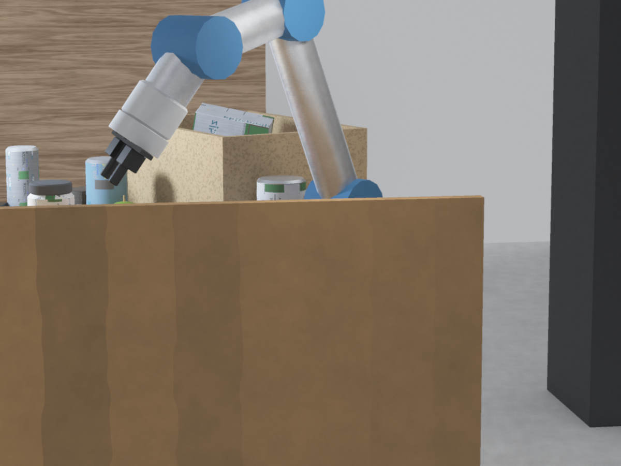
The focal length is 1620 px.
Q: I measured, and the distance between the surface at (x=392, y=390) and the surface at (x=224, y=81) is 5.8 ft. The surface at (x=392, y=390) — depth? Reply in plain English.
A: It's 5.8 ft away.
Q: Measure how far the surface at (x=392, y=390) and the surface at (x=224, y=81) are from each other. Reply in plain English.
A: It's 5.8 ft.
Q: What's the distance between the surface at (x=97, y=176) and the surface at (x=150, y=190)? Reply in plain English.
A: It comes to 0.4 ft.
